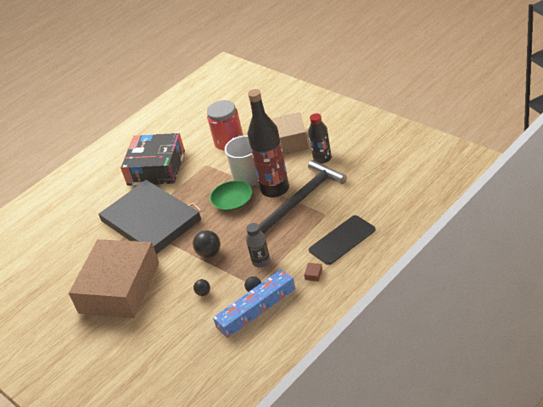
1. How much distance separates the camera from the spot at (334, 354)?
1.5 meters
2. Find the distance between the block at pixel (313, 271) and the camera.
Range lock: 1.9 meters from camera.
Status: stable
1.9 meters
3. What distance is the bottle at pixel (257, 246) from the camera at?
1.9 meters
